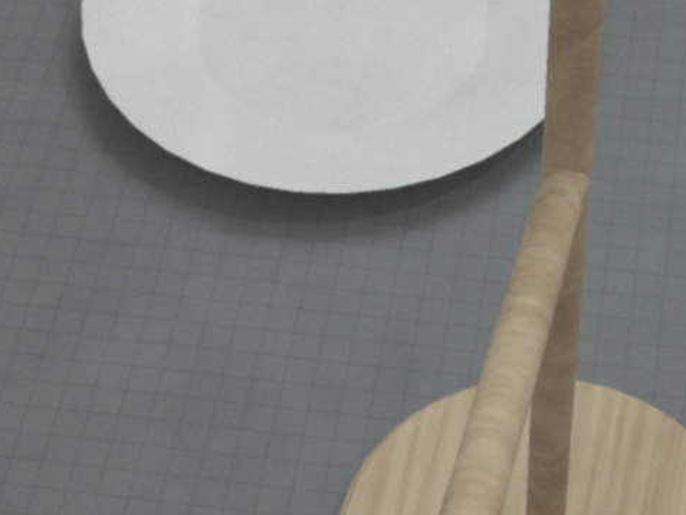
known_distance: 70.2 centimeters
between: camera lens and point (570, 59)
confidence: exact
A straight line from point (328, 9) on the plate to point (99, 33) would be 12.9 centimeters long.
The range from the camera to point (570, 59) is 70.2 centimeters.
